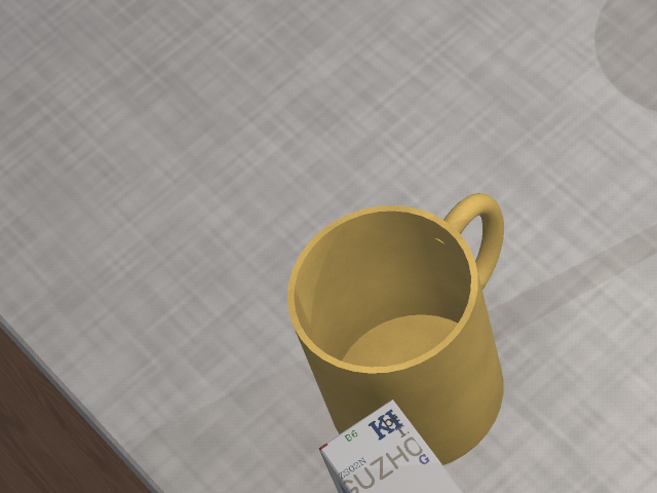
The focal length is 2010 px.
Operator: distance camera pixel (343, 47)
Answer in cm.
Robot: 106.4 cm
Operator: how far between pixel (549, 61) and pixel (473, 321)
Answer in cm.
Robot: 22.2 cm
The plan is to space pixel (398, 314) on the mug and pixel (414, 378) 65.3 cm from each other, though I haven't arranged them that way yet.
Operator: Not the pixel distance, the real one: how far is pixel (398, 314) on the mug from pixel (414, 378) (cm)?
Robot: 11.4 cm
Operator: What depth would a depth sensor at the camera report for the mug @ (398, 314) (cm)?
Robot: 96.6 cm
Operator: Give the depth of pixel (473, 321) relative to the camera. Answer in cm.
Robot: 86.1 cm
